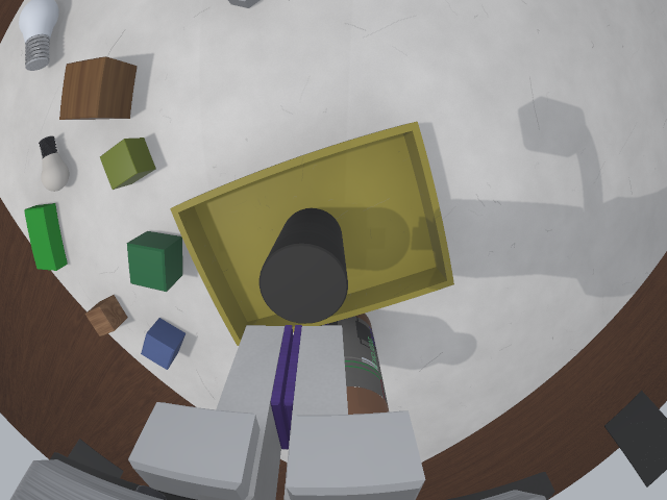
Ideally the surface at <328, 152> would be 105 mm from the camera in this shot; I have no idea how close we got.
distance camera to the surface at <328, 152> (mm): 178
